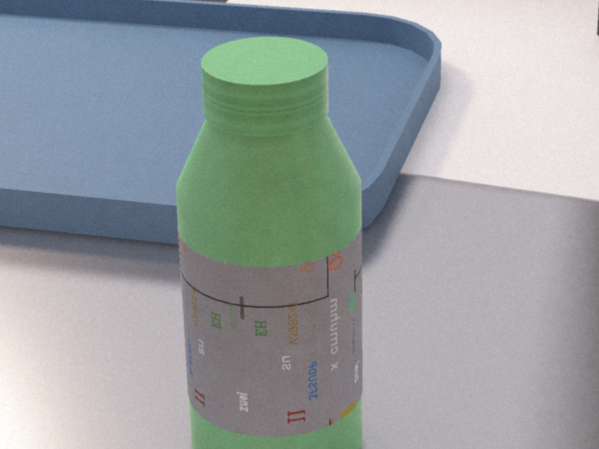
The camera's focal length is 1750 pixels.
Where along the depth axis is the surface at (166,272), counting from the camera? The depth is 54.3 cm.
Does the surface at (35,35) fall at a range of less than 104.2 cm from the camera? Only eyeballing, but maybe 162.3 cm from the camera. Yes
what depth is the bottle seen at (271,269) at 41.4 cm.
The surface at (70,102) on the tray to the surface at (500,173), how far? Roughly 16.6 cm.
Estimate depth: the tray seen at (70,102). It's 65.3 cm away.
